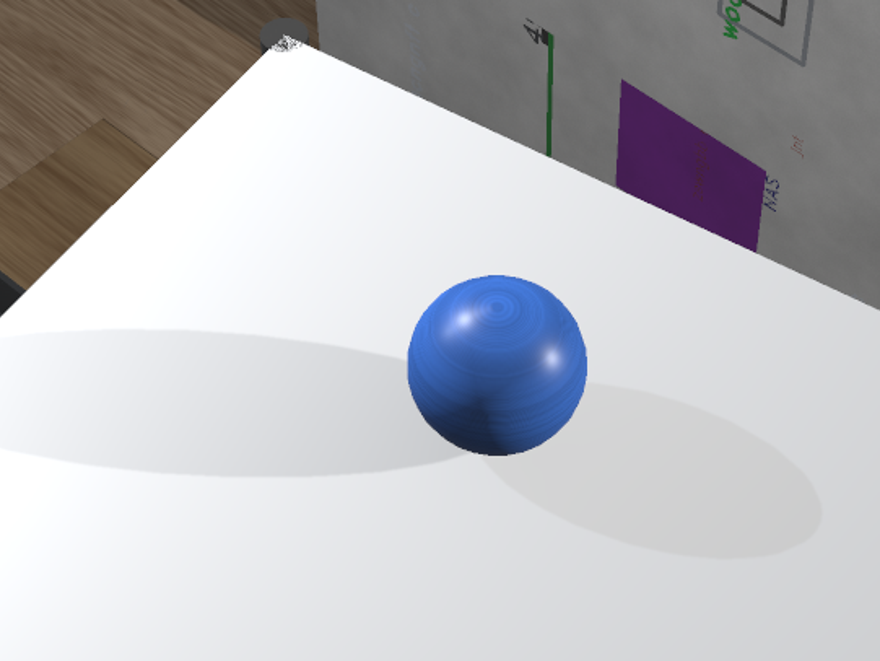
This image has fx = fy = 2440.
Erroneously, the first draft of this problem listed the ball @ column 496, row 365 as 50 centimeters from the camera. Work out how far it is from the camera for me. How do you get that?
Real size ≈ 3.9 cm
Endpoints: (407, 365), (586, 365)
Apparent size = 586 − 407 = 179 px
Depth = focal length × real size / apparent size = 2440 × 3.9 / 179 = 53.2 cm
